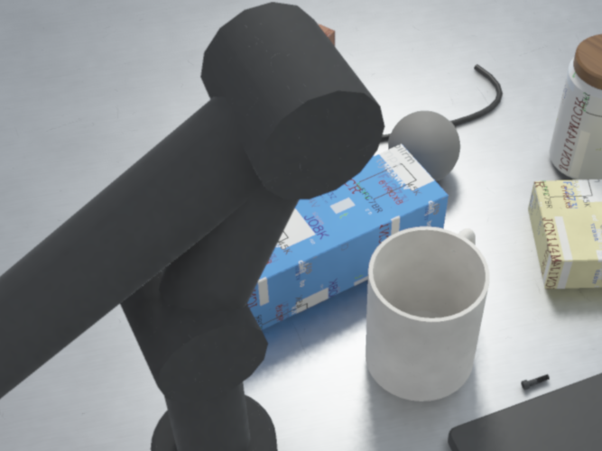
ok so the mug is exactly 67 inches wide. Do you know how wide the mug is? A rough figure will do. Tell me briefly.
Roughly 3 inches. The 67 inches figure must have the wrong number or unit.

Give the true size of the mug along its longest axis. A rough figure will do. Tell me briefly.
Maybe 5 inches.

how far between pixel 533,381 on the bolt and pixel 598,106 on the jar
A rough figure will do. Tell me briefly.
Around 10 inches, point to point.

